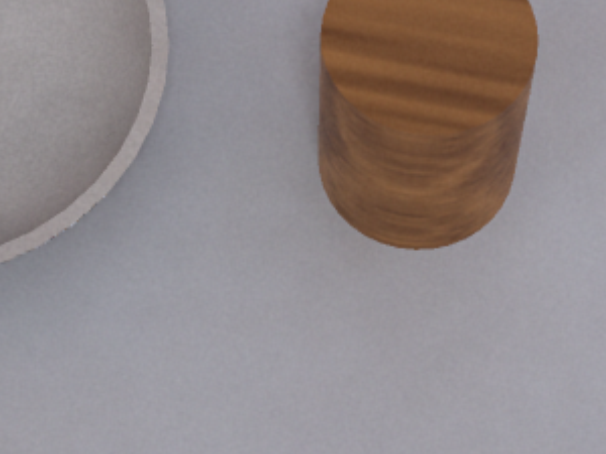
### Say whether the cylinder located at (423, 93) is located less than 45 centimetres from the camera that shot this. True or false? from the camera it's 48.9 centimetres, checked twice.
False

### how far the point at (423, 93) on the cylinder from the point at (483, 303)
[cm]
6.3

